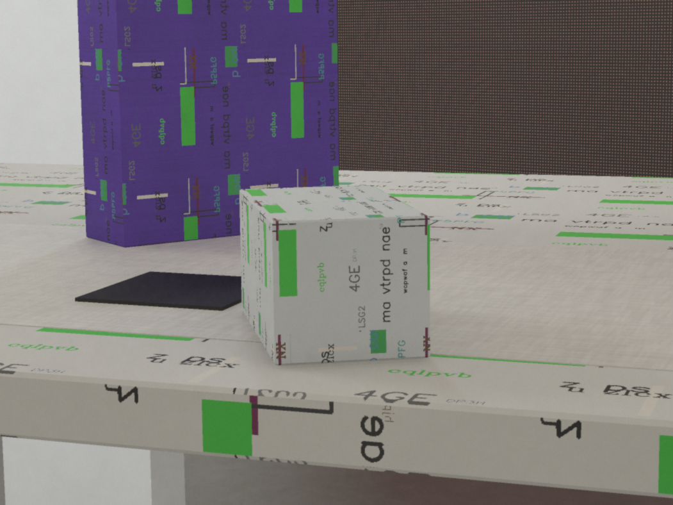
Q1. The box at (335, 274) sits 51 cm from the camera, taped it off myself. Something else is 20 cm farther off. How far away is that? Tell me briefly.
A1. It works out to 71 cm.

